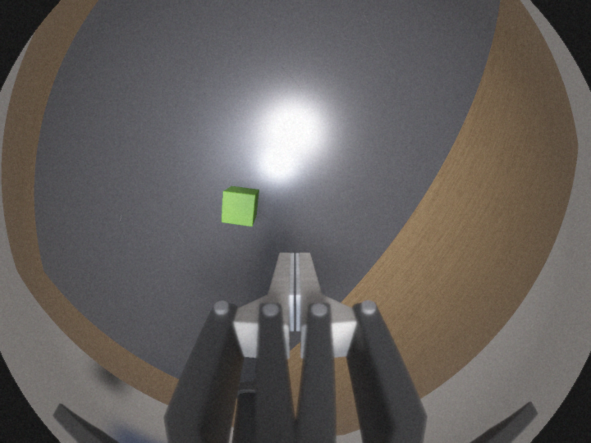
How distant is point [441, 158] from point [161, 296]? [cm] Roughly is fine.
37 centimeters
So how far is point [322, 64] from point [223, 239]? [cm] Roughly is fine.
19 centimeters
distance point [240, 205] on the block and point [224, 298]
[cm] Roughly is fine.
12 centimeters
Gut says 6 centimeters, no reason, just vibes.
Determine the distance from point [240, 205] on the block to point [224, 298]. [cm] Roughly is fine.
12 centimeters
